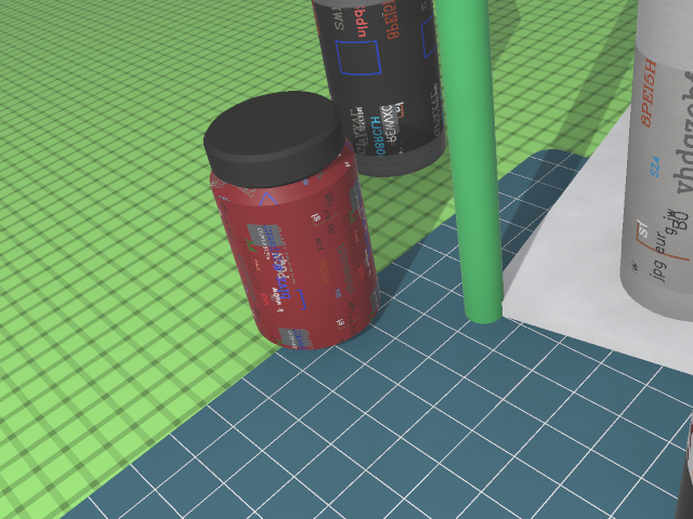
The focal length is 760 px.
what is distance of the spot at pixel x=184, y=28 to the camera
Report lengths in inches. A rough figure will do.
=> 29
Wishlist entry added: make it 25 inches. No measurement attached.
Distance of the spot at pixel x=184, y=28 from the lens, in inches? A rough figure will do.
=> 29
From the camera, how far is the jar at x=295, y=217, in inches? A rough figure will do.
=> 12
